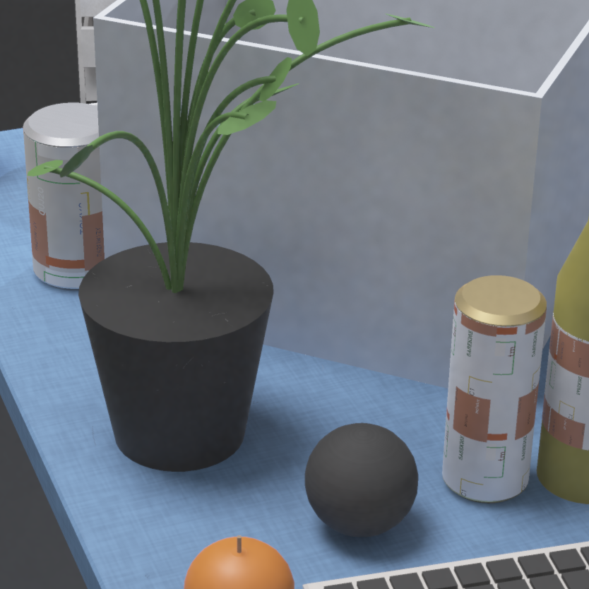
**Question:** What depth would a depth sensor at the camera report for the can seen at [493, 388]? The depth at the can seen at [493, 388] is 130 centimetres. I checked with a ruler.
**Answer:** 130 centimetres

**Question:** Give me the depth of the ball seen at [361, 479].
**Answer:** approx. 127.2 centimetres

